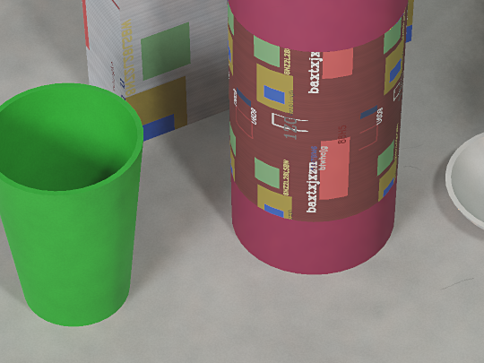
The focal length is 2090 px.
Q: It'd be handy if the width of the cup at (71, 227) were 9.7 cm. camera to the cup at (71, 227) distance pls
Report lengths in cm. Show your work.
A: Physical span ≈ 7.2 cm
Edge pixels: (2, 224), (139, 183)
Apparent span = √((139 − 2)² + (224 − 183)²) = 143 px
Depth = focal length × physical span ÷ apparent span = 2090 × 7.2 ÷ 143 = 105.2 cm
